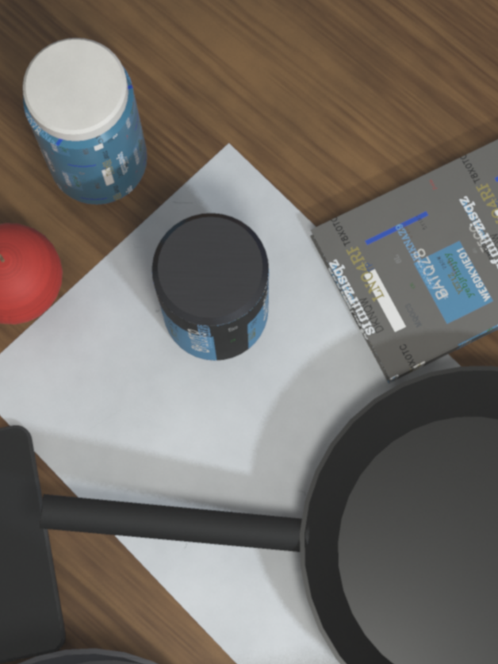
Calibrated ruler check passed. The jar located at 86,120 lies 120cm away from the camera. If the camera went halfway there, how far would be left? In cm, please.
60 cm
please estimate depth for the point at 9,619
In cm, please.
about 127.1 cm
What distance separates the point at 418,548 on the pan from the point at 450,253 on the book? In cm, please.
about 28.3 cm
